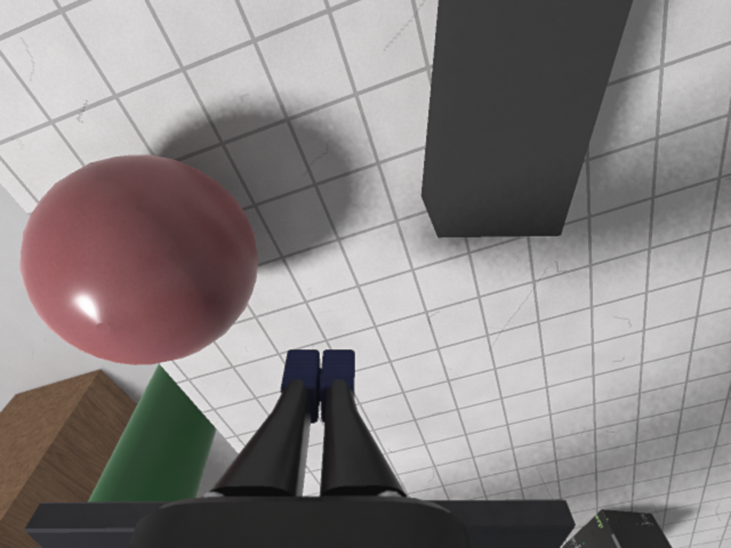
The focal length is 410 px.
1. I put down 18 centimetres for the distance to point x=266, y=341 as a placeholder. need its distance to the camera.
Roughly 20.1 centimetres
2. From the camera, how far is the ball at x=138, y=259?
Roughly 10.3 centimetres
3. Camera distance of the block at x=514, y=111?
Roughly 11.3 centimetres
